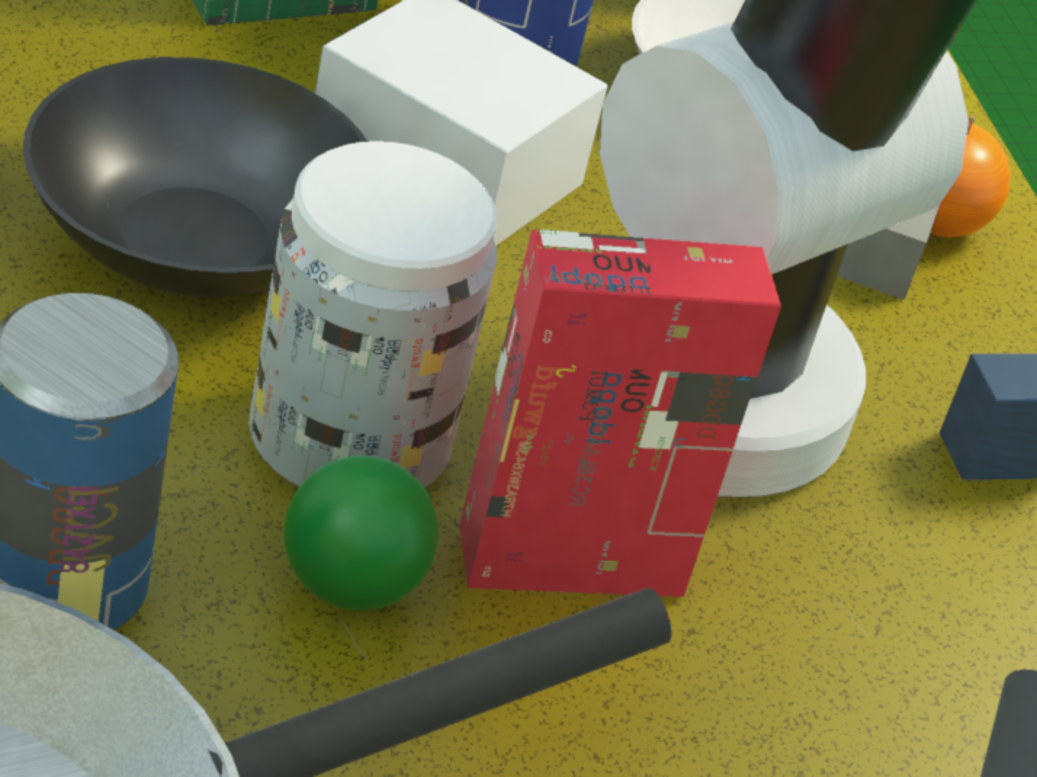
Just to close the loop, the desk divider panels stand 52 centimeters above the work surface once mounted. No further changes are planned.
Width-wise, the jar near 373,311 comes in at 8 centimeters.
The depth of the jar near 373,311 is 94 centimeters.
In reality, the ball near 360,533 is 6 centimeters wide.
